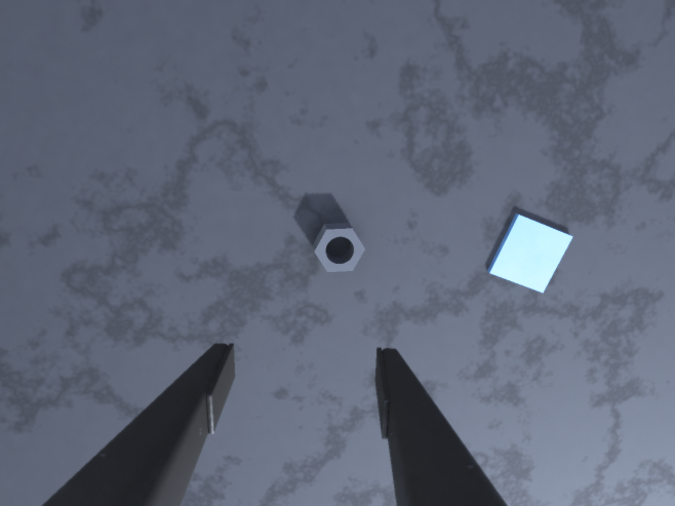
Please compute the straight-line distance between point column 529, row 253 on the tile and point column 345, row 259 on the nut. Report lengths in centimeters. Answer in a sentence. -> Going straight from point column 529, row 253 on the tile to point column 345, row 259 on the nut covers 14.6 cm.
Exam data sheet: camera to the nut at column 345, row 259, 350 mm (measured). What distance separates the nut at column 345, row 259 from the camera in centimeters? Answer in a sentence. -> The range from the camera to the nut at column 345, row 259 is 35 cm.
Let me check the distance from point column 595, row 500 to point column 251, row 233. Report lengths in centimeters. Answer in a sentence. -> The straight-line distance between point column 595, row 500 and point column 251, row 233 is 41.2 cm.
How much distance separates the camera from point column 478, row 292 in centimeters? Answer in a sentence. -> Point column 478, row 292 sits 38.2 cm from the camera.
